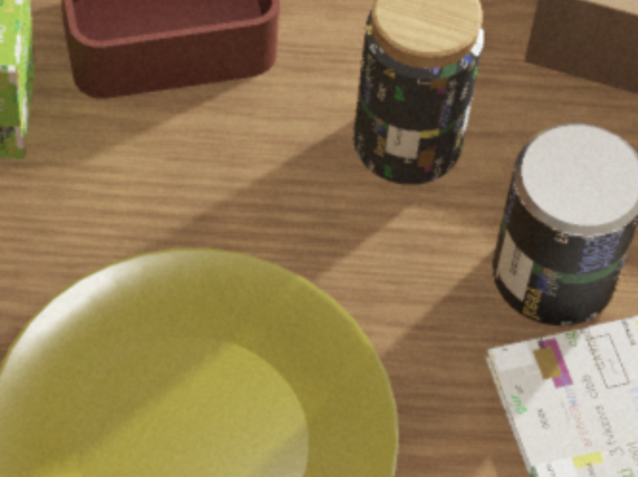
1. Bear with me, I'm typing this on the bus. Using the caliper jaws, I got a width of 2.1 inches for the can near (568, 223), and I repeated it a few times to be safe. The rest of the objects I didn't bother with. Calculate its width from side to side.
The physical width of the can near (568, 223) comes out to 2.1 inches.
